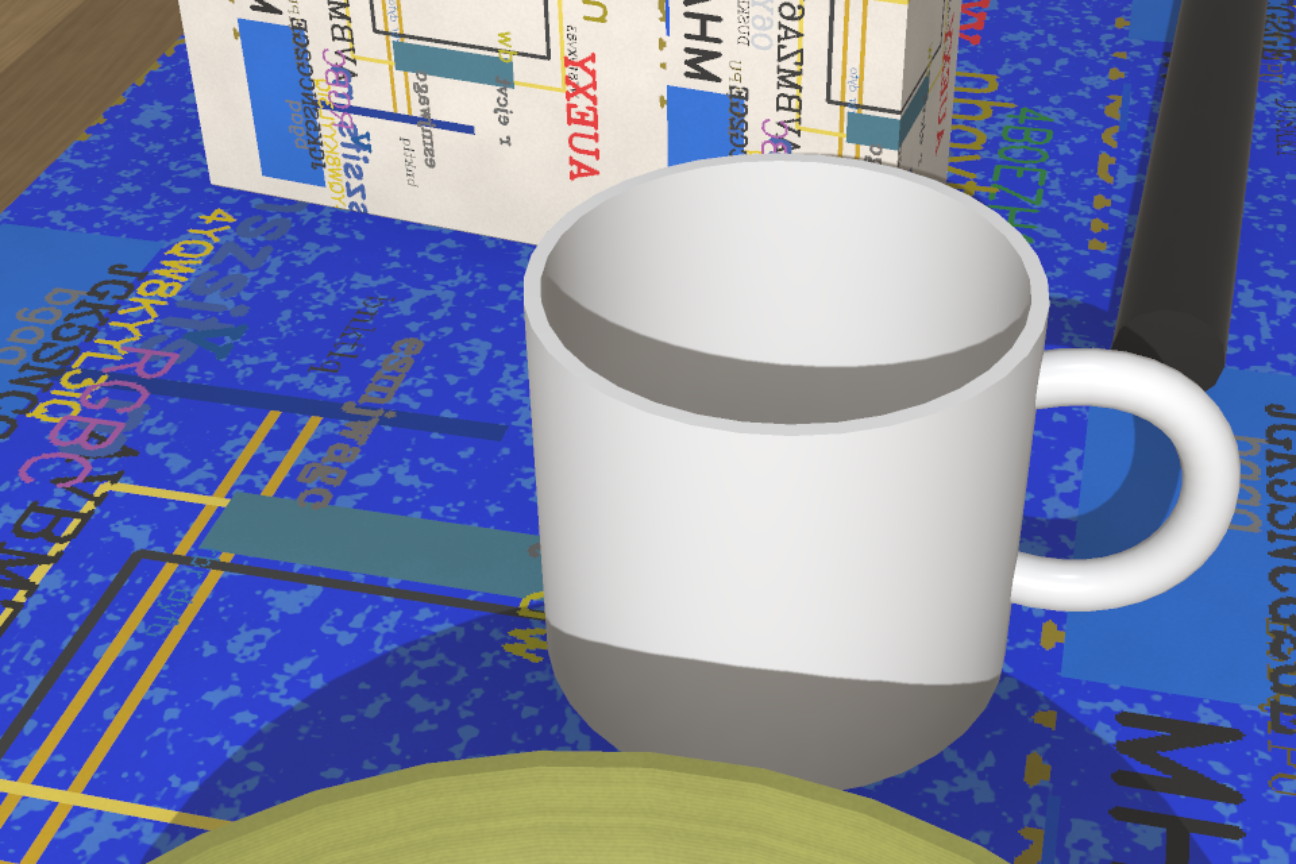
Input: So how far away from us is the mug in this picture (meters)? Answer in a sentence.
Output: Seen from the camera, the mug lies at a depth of 0.306m.
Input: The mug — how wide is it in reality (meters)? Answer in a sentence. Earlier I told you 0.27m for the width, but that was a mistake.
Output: The mug has a width of 0.121m.
